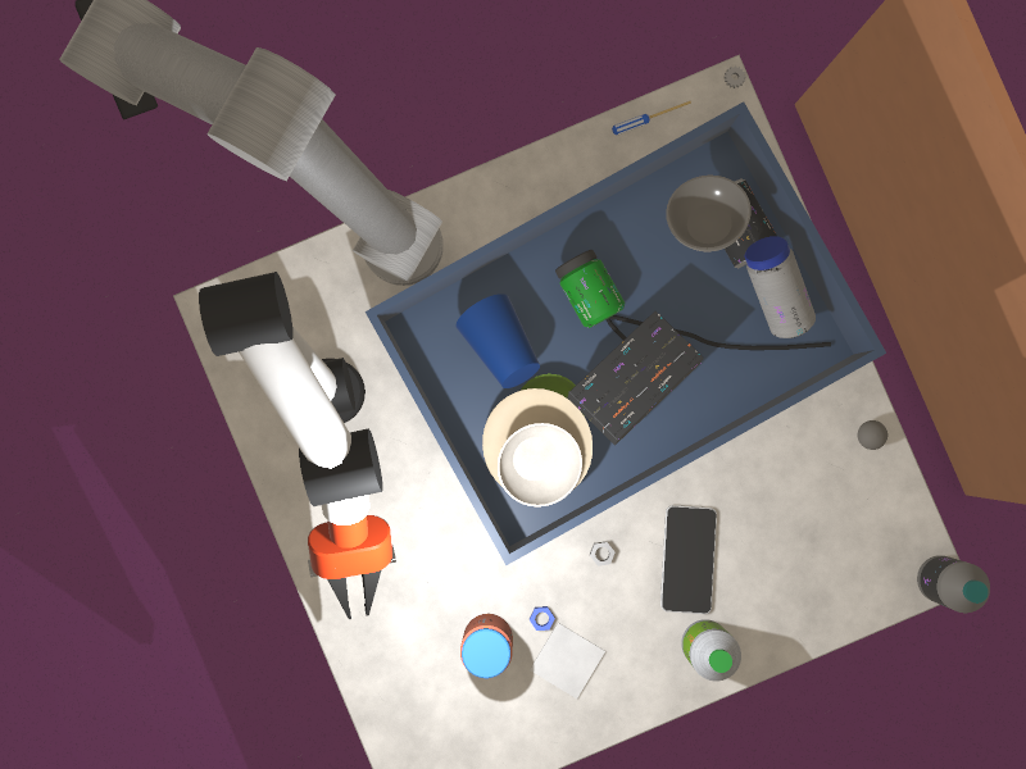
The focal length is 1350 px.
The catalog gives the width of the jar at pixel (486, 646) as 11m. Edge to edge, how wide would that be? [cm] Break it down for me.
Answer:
11m can't be right, so I'll go by the picture.
Distance from the camera ≈ 182.6 cm
Edges: (461, 645), (512, 645)
Apparent span = 512 − 461 = 51 px
Physical span = distance from the camera × apparent span ÷ focal length = 182.6 × 51 ÷ 1350 = 6.9 cm
